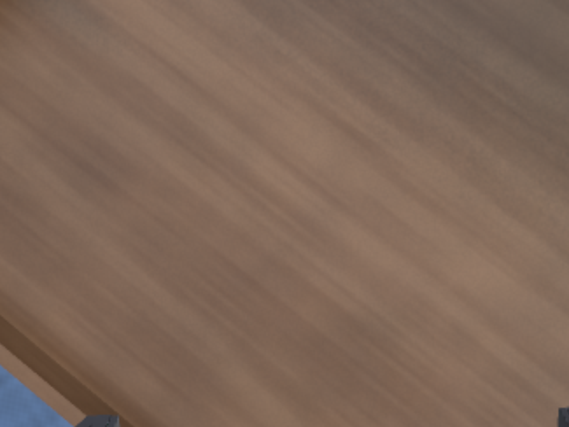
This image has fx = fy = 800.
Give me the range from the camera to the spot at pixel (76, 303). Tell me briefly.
The spot at pixel (76, 303) sits 234 mm from the camera.
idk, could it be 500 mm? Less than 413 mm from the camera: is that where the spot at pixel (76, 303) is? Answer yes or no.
yes
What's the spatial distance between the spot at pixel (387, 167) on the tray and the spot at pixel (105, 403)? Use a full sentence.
Taking depth into account, the spot at pixel (387, 167) on the tray and the spot at pixel (105, 403) are 105 mm apart.
